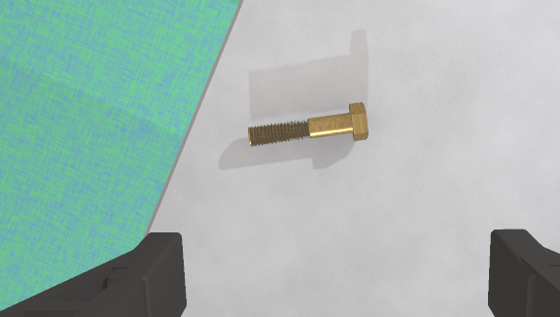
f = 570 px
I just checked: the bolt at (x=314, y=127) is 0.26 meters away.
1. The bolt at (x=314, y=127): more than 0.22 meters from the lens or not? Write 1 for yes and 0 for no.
1
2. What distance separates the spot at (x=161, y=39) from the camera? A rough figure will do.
Seen from the camera, the spot at (x=161, y=39) lies at a depth of 0.95 meters.
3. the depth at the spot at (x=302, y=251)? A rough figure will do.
Seen from the camera, the spot at (x=302, y=251) lies at a depth of 0.28 meters.
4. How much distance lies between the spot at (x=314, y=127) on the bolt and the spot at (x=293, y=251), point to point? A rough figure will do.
A string stretched from the spot at (x=314, y=127) on the bolt to the spot at (x=293, y=251) would measure 0.07 meters.
